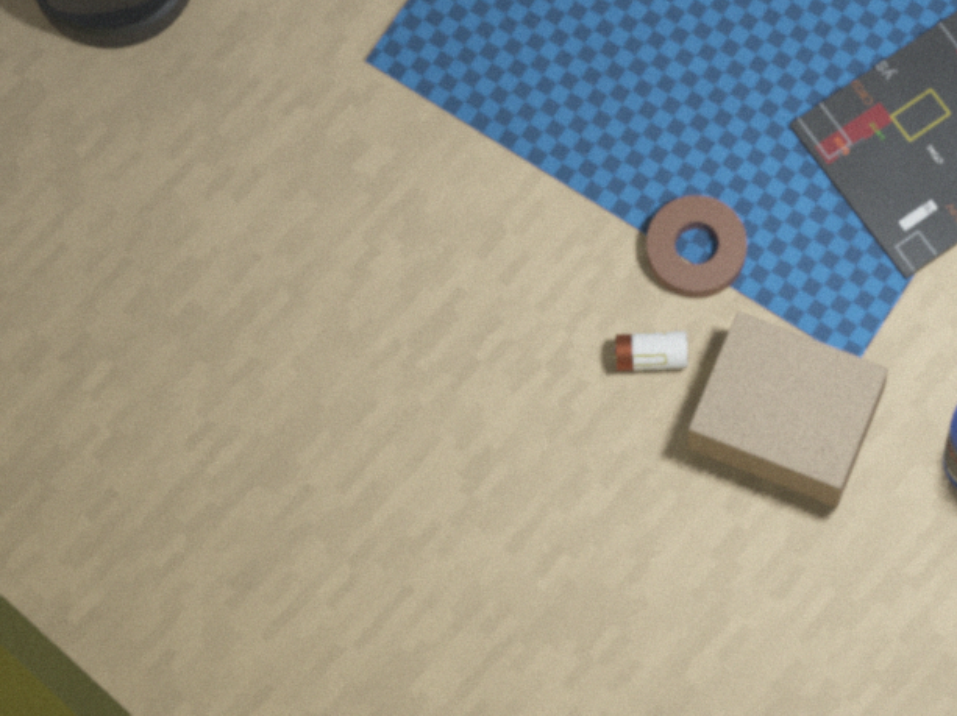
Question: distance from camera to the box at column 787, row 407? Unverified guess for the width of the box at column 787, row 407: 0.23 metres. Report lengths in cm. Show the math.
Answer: Real size ≈ 11.4 cm
Endpoints: (710, 378), (864, 438)
Size in pixels = √((864 − 710)² + (438 − 378)²) = 165 px
Focal length ≈ 4230 px
Depth = focal length × real size ÷ size in pixels = 4230 × 11.4 ÷ 165 = 292.3 cm
